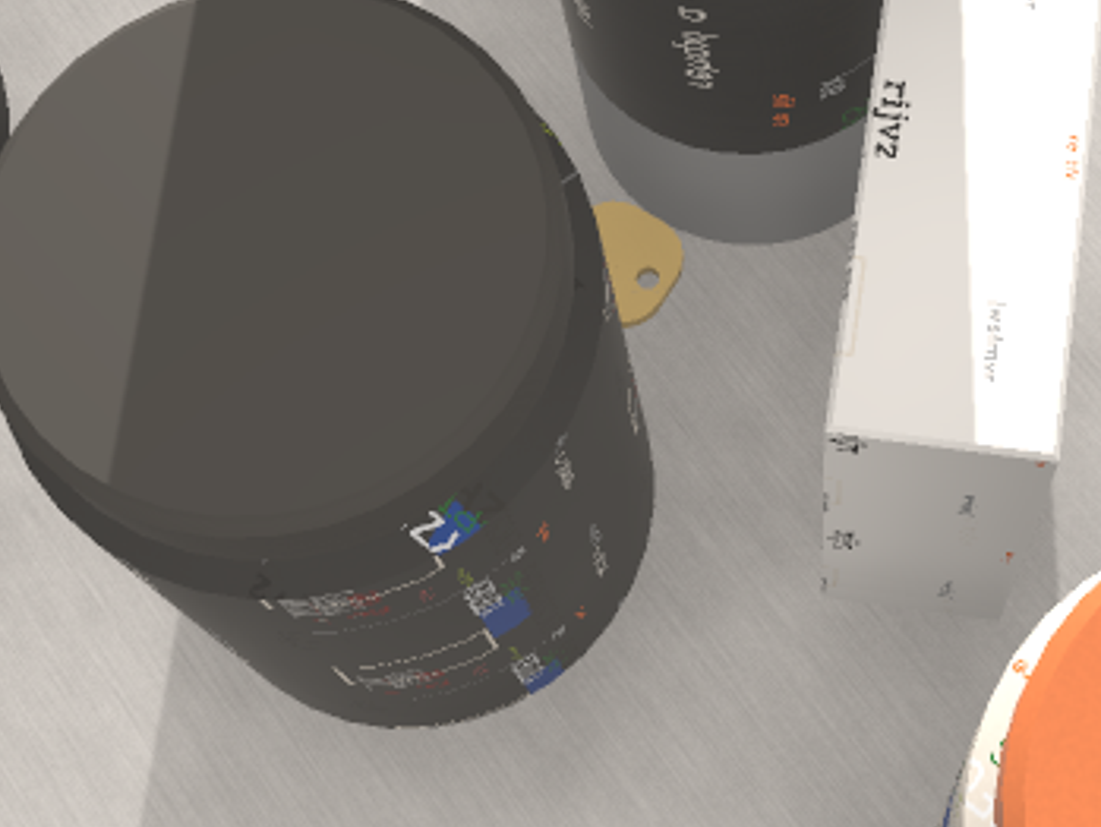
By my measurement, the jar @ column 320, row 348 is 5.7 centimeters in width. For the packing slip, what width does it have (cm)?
5.7
